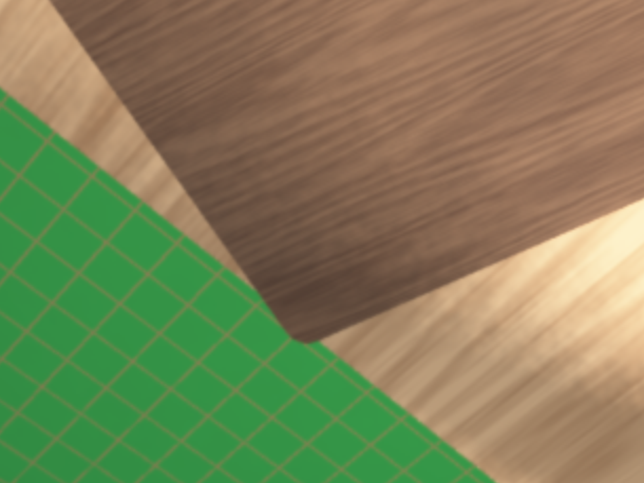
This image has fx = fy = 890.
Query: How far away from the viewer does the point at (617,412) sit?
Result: Roughly 34.7 centimeters.
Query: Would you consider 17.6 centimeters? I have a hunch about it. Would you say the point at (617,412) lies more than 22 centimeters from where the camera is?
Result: yep
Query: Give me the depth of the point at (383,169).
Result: It's 32 centimeters away.
